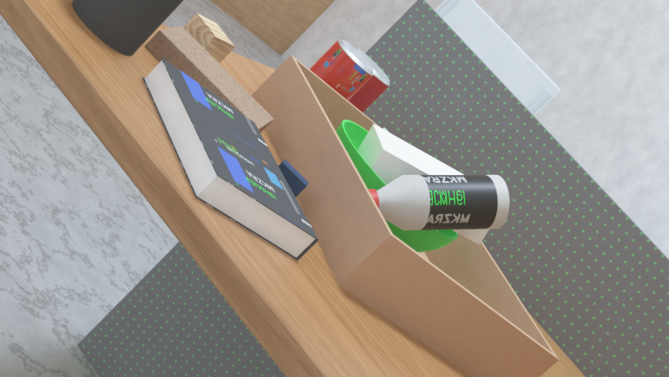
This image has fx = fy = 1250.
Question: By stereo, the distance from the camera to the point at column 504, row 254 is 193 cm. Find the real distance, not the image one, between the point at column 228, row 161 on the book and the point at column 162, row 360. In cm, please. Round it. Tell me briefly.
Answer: Straight line: 102 cm.

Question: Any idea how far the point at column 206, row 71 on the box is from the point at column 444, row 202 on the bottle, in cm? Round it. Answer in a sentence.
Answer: It comes to 30 cm.

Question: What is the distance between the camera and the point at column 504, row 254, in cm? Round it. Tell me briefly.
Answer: 193 cm, going by the figure you gave.

